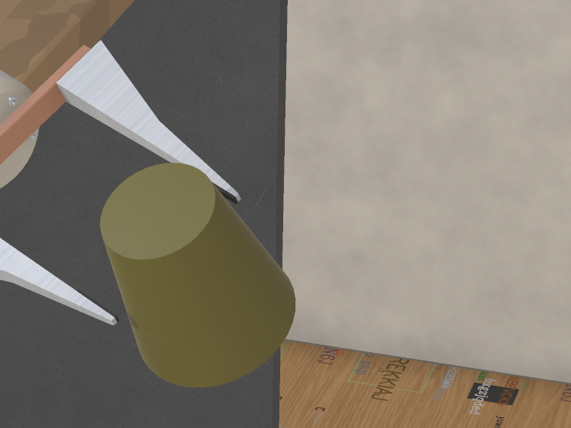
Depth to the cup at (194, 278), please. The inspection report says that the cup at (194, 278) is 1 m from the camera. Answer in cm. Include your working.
Depth = 100.0 cm (from the question)
There's nothing to calculate: the depth is 100.0 cm.
